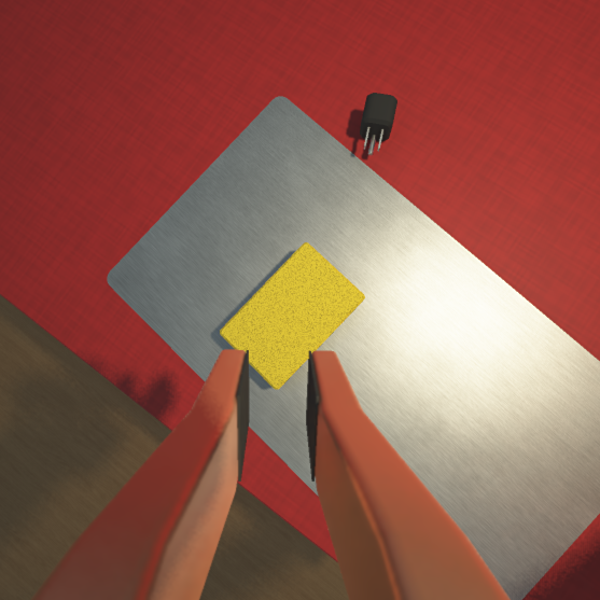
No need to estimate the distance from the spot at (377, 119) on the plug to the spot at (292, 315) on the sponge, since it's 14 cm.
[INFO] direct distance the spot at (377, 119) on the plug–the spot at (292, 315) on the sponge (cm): 14
